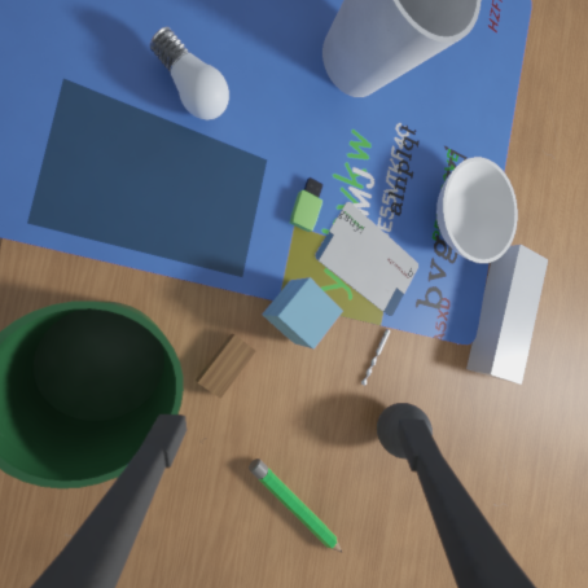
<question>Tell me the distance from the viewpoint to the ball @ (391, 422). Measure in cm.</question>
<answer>26.8 cm.</answer>
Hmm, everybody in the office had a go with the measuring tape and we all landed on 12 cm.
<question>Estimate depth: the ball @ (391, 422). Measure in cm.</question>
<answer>12 cm.</answer>
